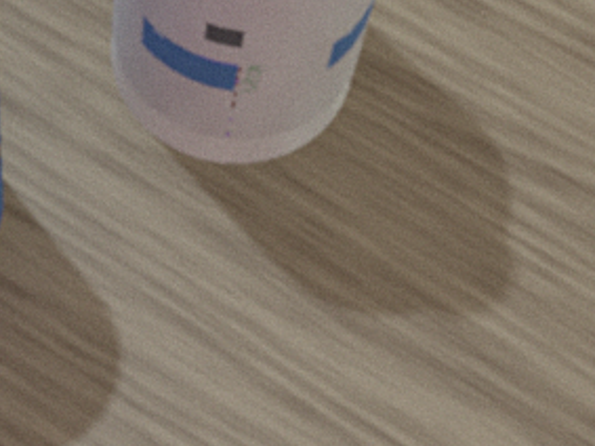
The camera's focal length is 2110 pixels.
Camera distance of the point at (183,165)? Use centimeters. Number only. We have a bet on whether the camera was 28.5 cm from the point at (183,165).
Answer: 56.7
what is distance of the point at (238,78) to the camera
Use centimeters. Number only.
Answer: 52.3
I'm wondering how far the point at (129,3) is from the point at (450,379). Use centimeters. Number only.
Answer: 12.8
